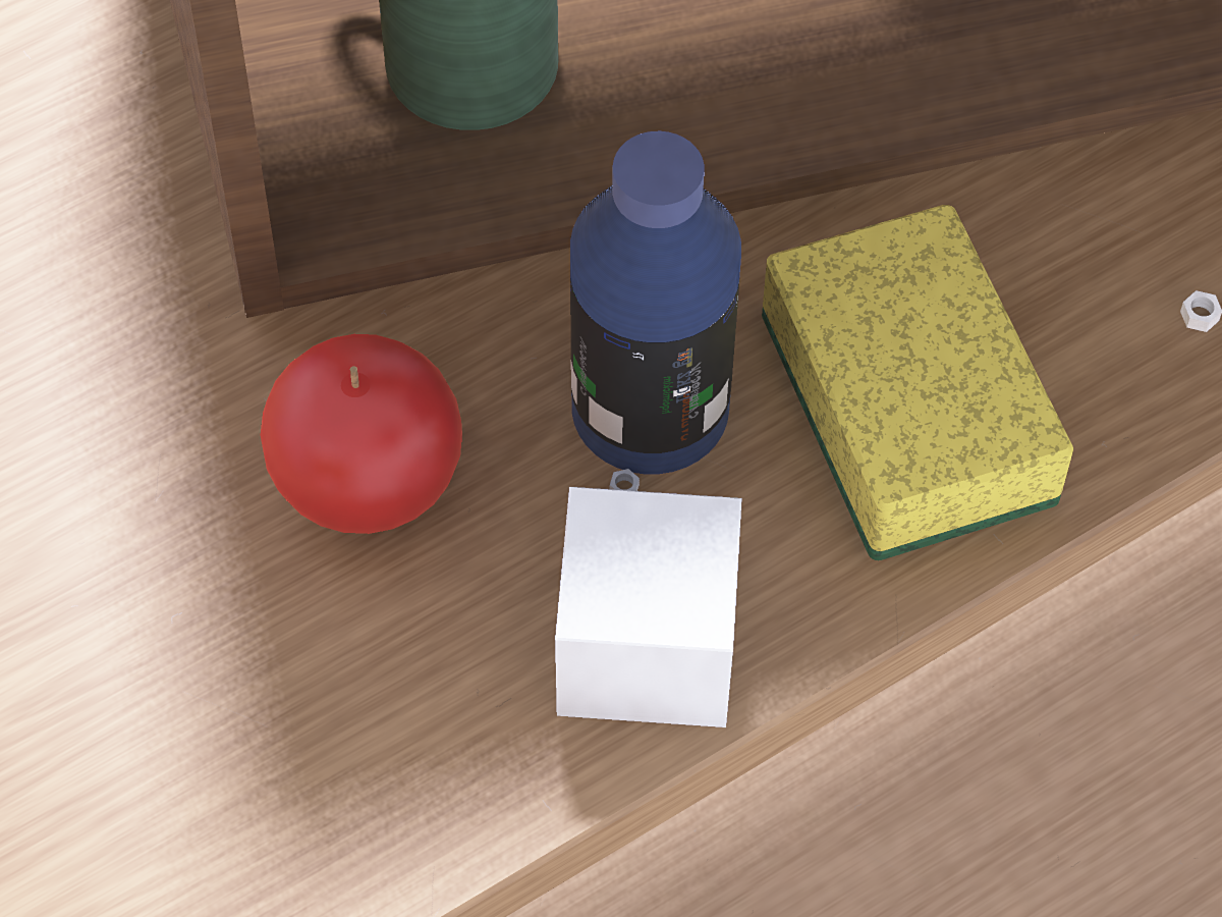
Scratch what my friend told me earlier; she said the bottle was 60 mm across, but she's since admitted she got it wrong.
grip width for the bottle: 57 mm
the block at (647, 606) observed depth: 1004 mm
